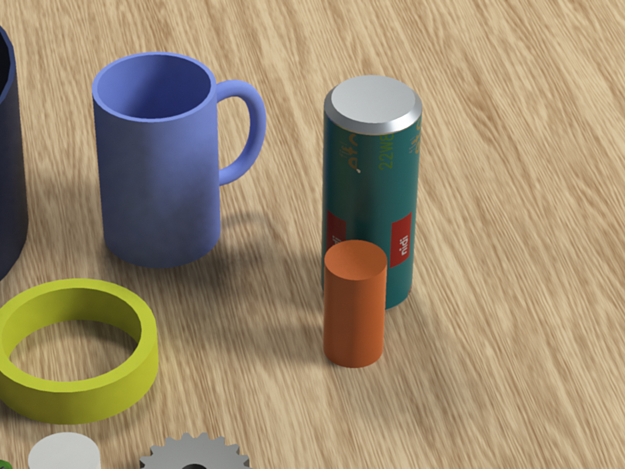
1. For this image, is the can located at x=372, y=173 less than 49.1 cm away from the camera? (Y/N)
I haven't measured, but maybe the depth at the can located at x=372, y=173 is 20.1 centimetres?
N.
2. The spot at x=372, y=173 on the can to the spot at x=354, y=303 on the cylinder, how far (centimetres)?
7 cm.
